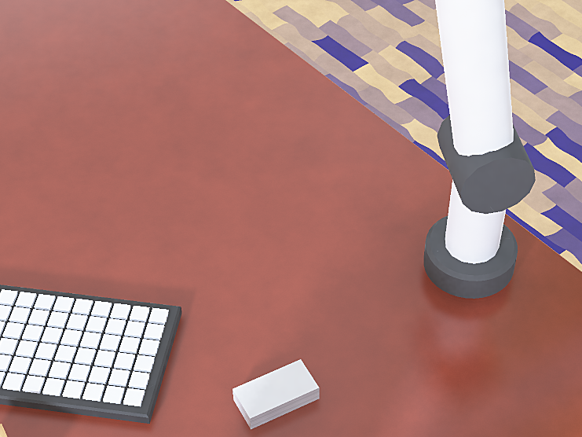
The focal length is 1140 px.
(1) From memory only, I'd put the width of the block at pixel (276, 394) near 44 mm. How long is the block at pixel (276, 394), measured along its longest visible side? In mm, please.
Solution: Approx. 74 mm
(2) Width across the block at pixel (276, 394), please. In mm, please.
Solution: Approx. 41 mm
